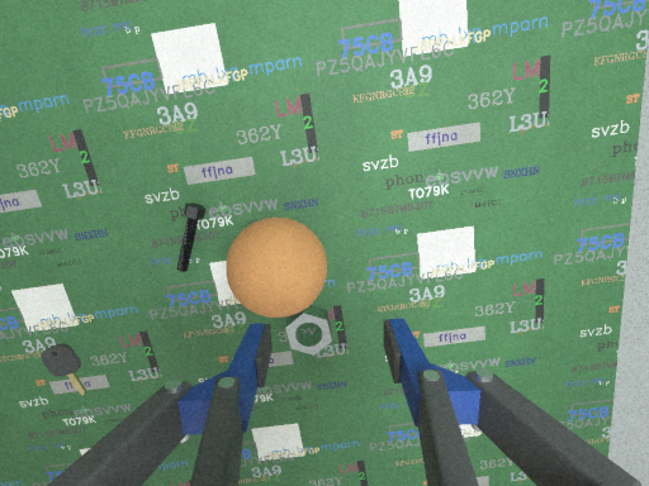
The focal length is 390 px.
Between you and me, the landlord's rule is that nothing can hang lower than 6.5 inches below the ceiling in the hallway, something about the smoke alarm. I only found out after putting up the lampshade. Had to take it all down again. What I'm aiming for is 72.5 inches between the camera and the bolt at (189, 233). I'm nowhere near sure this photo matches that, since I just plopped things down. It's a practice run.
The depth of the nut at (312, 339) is 11.9 inches.
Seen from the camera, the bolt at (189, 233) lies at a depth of 10.8 inches.
